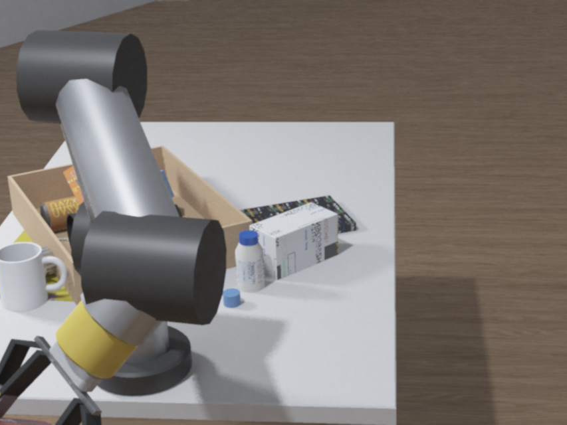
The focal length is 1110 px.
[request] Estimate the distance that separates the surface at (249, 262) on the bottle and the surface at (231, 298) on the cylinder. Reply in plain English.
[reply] Straight-line distance, the surface at (249, 262) on the bottle to the surface at (231, 298) on the cylinder: 6.5 centimetres.
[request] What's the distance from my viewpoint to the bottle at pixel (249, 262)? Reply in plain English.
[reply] In camera coordinates, the bottle at pixel (249, 262) has a depth of 169.7 centimetres.
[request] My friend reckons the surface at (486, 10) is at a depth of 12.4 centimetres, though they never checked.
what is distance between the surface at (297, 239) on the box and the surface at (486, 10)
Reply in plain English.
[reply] Between the surface at (297, 239) on the box and the surface at (486, 10), the distance is 436.3 centimetres.
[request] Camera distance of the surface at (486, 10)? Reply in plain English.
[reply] The surface at (486, 10) sits 584.3 centimetres from the camera.
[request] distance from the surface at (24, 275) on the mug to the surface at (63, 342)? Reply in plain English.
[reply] Measured in 3D, the distance from the surface at (24, 275) on the mug to the surface at (63, 342) is 59.1 centimetres.
